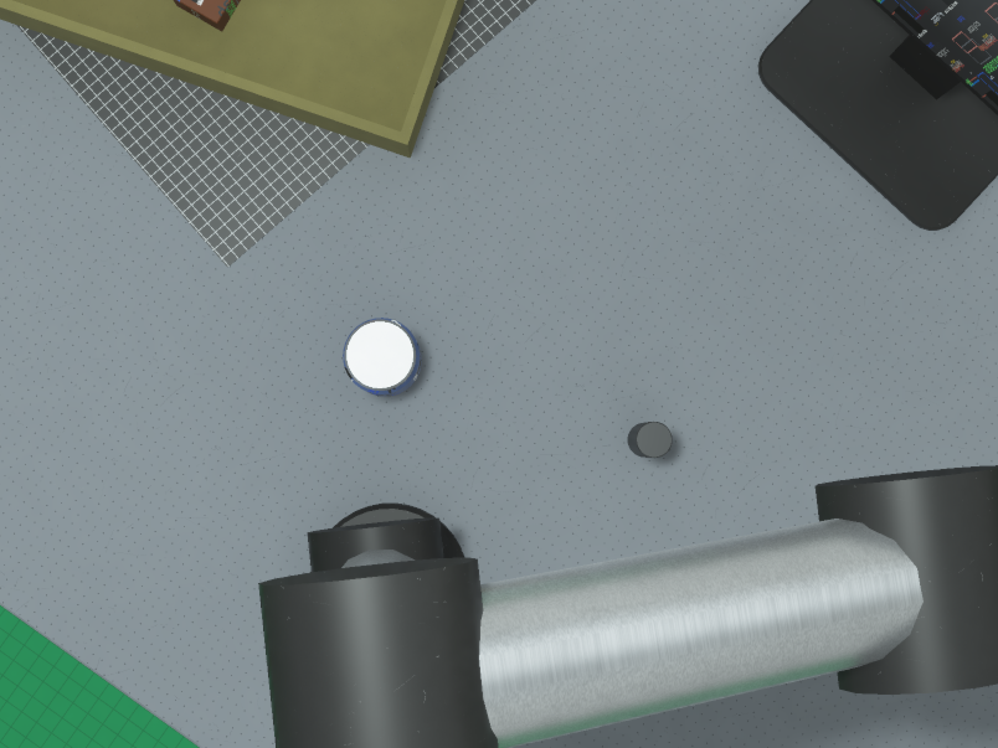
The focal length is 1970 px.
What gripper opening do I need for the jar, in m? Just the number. 0.06
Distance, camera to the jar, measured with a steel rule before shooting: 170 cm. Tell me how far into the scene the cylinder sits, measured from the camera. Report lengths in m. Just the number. 1.71
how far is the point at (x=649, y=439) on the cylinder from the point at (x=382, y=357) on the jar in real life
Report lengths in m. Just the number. 0.24
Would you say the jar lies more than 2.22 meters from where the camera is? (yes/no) No
